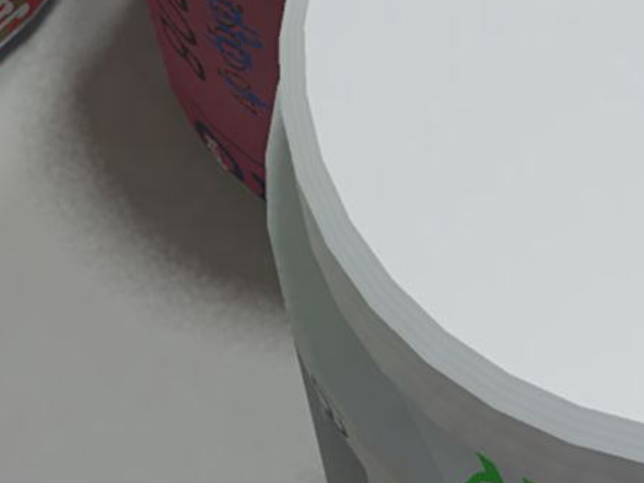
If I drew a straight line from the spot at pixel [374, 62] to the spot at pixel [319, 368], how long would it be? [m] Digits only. 0.025
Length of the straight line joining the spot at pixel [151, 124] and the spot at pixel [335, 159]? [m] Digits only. 0.154
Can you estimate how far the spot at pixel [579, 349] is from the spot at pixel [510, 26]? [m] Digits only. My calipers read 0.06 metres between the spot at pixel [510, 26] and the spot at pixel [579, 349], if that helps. 0.06
